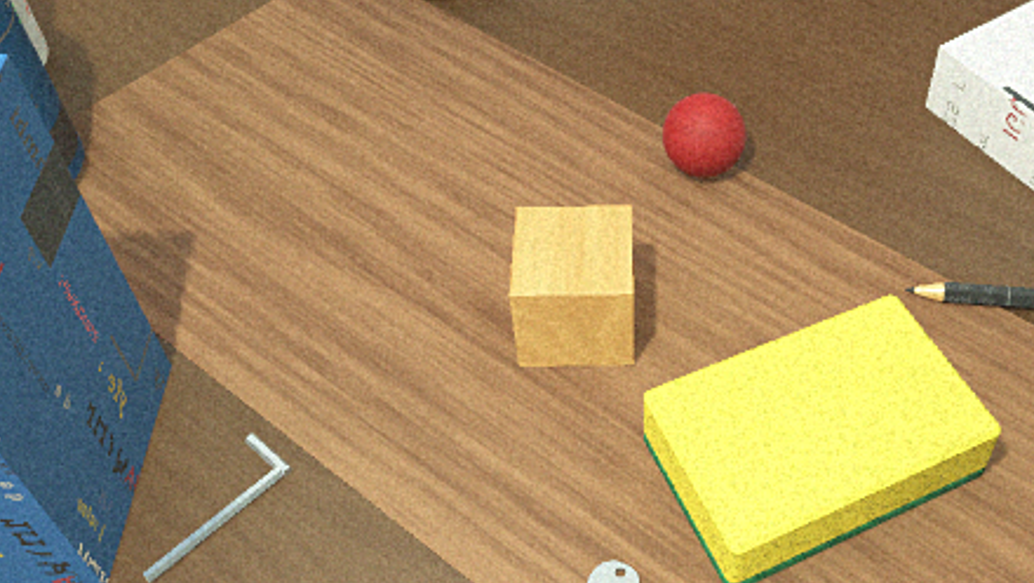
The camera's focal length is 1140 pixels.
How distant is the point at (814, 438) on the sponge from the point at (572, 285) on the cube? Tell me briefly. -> Around 10.9 centimeters, point to point.
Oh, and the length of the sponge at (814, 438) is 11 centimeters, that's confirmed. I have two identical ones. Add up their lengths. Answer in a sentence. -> It works out to 22 centimeters.
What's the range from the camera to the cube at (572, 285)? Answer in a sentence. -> The depth is 41.9 centimeters.
